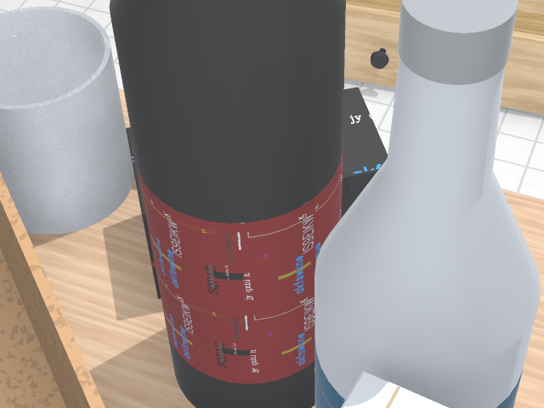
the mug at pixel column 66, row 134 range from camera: 22.6 inches.
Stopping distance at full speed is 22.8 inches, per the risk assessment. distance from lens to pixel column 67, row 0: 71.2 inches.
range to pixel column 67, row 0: 71.2 inches.
